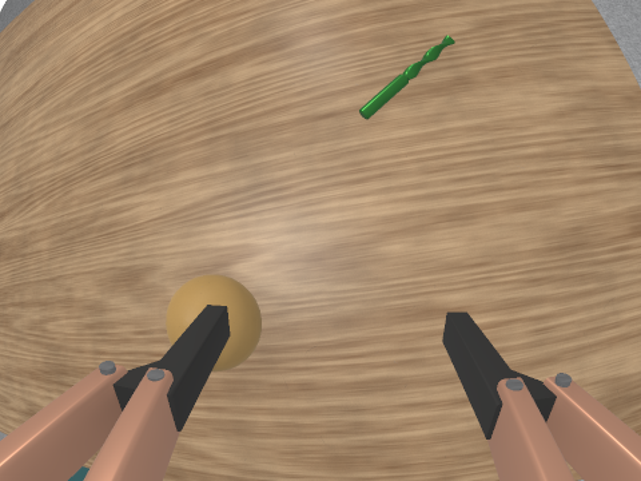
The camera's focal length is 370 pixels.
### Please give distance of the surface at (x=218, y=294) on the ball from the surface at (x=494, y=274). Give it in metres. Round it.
~0.18 meters

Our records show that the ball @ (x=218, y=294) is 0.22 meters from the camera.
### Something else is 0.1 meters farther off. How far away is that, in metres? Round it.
0.32 meters

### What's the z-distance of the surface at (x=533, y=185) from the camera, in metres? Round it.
~0.23 meters

